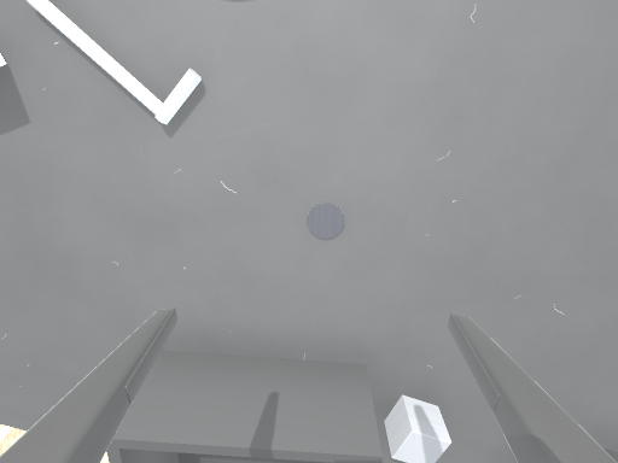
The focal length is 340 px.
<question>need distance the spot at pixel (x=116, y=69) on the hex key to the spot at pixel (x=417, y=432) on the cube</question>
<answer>About 30.6 centimeters.</answer>
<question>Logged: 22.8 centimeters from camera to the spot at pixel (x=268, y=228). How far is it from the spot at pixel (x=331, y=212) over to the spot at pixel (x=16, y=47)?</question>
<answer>About 20 centimeters.</answer>
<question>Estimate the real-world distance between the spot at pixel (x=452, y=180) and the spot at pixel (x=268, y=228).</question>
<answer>About 12 centimeters.</answer>
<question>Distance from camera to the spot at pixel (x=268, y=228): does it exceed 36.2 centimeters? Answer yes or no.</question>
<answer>No.</answer>
